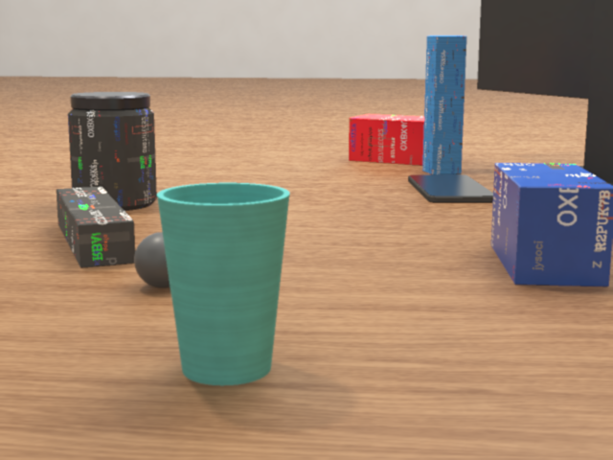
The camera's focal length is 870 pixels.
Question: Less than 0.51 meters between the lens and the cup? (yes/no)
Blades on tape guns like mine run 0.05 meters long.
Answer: yes

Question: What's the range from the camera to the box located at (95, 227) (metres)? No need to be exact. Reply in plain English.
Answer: Measured from the camera, the box located at (95, 227) is 0.67 meters away.

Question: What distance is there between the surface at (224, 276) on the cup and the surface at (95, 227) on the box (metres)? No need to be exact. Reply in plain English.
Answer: The distance from the surface at (224, 276) on the cup to the surface at (95, 227) on the box is 0.28 meters.

